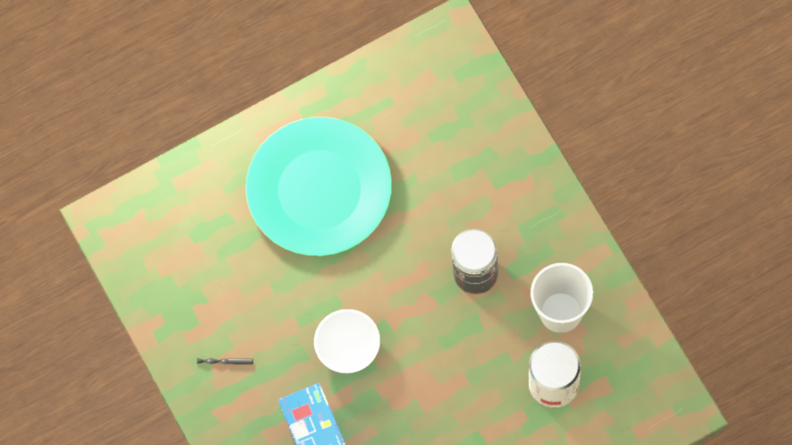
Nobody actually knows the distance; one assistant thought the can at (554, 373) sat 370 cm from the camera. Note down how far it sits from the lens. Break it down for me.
Real size ≈ 7.1 cm
Opposite edges: (529, 374), (579, 374)
Apparent size = 579 − 529 = 50 px
Focal length ≈ 2600 px
Depth = focal length × real size ÷ apparent size = 2600 × 7.1 ÷ 50 = 369.2 cm
